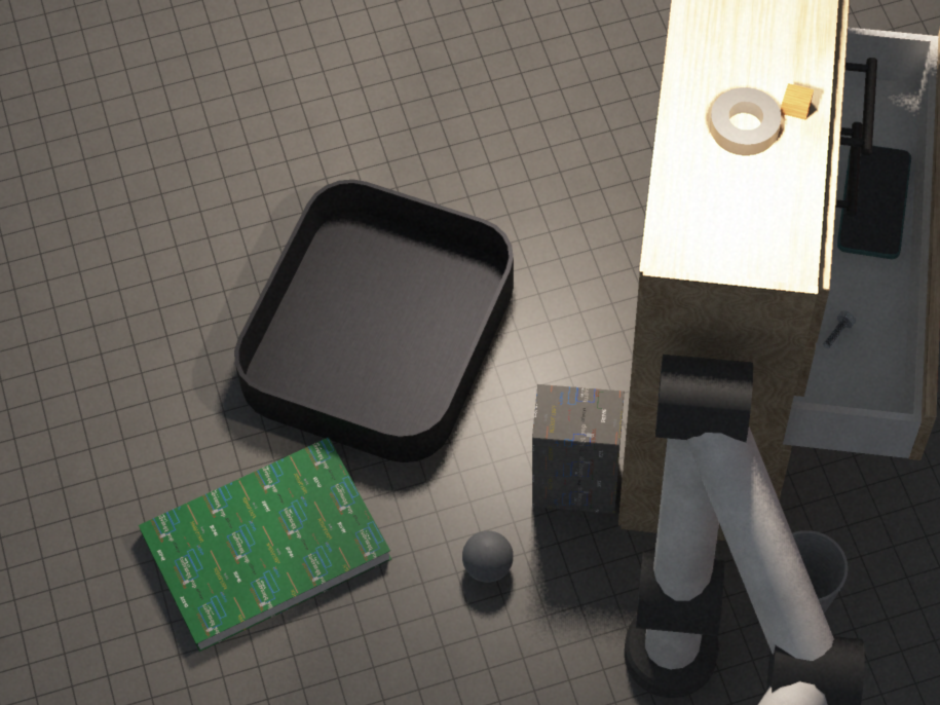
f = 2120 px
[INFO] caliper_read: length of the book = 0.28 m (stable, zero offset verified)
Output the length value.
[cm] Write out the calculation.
Actual size: about 28.0 cm, as given
So the length is 28.0 cm.
